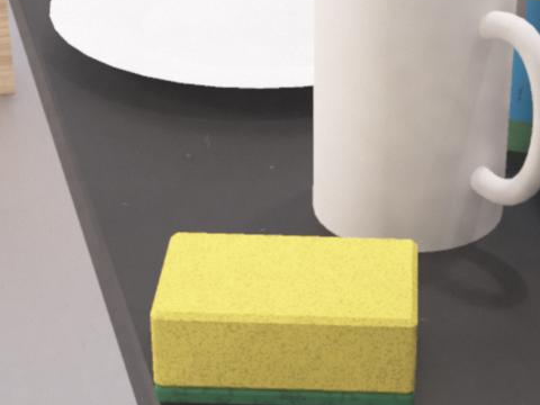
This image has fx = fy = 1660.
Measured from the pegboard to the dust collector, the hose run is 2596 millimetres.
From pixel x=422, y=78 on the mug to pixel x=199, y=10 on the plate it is 276 millimetres.
